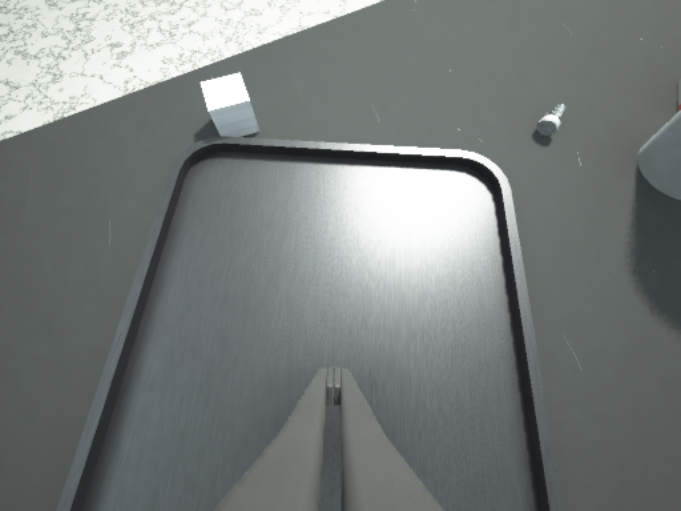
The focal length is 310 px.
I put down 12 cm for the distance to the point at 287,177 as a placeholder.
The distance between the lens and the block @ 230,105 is 22.3 cm.
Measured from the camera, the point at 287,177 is 23.2 cm away.
